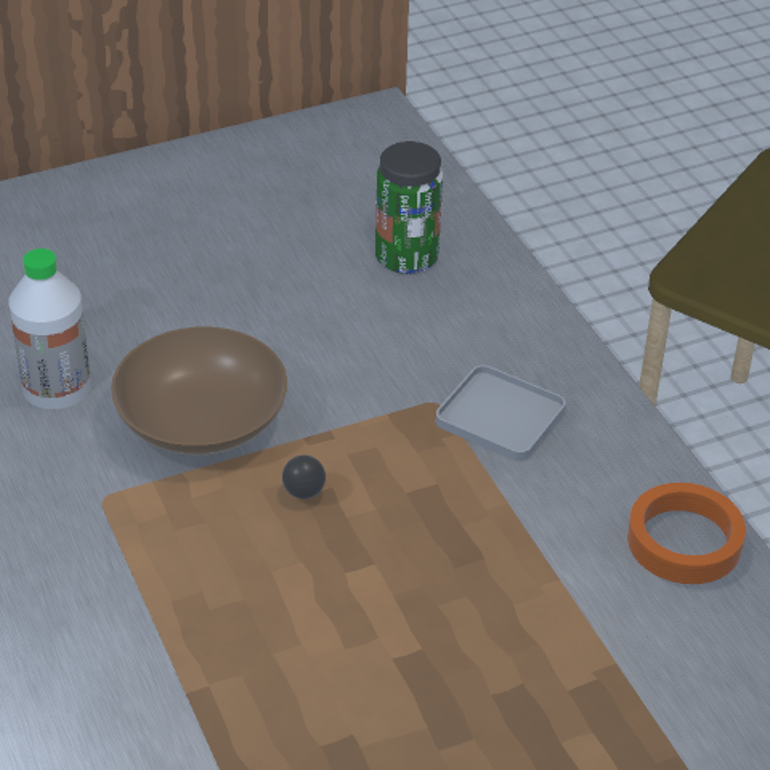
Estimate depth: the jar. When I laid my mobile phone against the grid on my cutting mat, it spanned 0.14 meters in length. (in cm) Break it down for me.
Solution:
True size ≈ 13.6 cm
Opposite edges: (406, 273), (411, 142)
Size in pixels = √((411 - 406)² + (273 - 142)²) = 131 px
Focal length ≈ 1830 px
Depth = focal length · true size / size in pixels = 1830 · 13.6 / 131 = 190.0 cm
